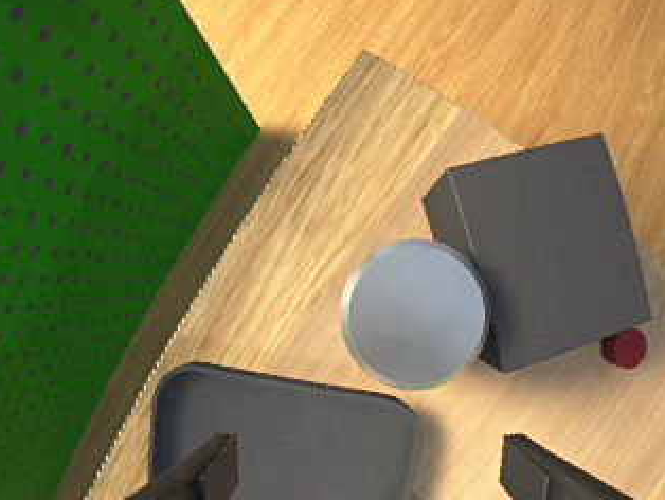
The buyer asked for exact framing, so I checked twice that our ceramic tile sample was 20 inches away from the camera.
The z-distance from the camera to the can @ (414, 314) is 9 inches.
